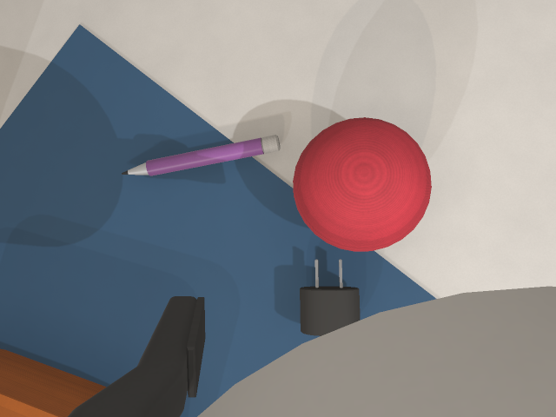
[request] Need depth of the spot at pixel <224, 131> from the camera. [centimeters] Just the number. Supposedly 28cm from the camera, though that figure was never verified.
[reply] 27
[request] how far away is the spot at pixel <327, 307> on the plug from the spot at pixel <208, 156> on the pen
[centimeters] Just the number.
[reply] 11
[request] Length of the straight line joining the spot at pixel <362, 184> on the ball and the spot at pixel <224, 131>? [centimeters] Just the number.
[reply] 11
